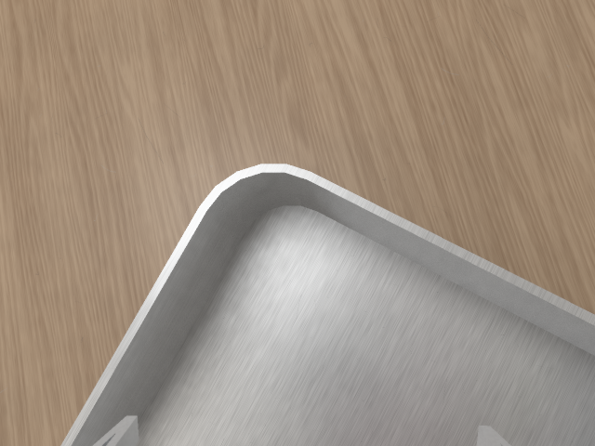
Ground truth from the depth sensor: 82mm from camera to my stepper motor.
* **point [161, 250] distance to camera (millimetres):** 276
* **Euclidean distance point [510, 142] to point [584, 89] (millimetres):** 59
